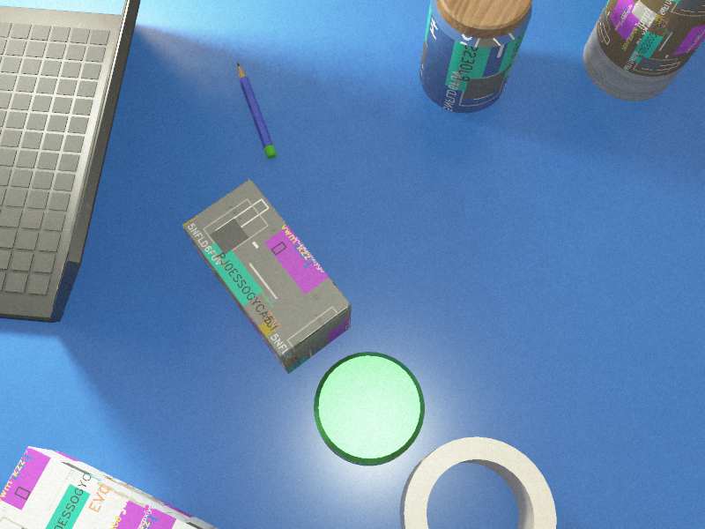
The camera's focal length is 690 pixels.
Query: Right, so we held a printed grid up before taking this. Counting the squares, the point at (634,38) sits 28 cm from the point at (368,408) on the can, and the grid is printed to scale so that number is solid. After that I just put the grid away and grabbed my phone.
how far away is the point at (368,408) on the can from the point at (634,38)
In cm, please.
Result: 28 cm
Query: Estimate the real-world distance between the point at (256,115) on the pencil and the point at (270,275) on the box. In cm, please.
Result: 14 cm
